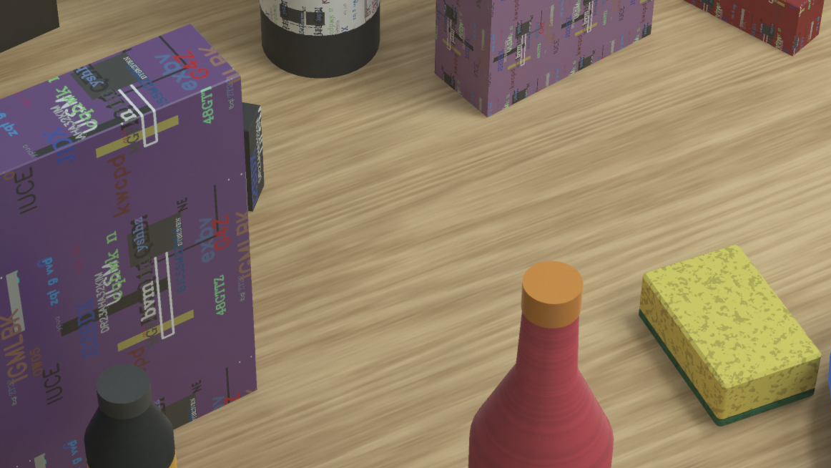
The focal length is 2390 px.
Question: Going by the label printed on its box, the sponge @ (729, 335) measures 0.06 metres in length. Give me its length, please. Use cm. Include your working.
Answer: Real size ≈ 6.0 cm, as given
No estimate is needed, so the answer is 6.0 cm.
